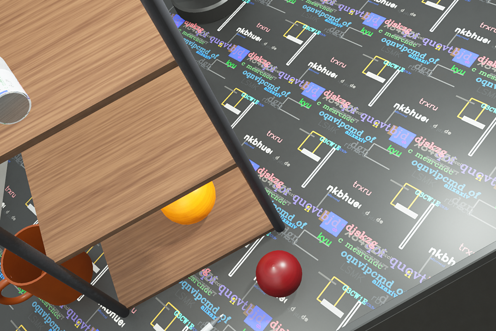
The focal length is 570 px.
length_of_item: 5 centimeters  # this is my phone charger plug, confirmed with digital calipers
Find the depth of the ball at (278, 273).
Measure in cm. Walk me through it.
Actual span ≈ 5.5 cm
Endpoints: (255, 274), (302, 274)
Apparent span = 302 - 255 = 47 px
Distance = focal length * actual span / apparent span = 570 * 5.5 / 47 = 66.7 cm
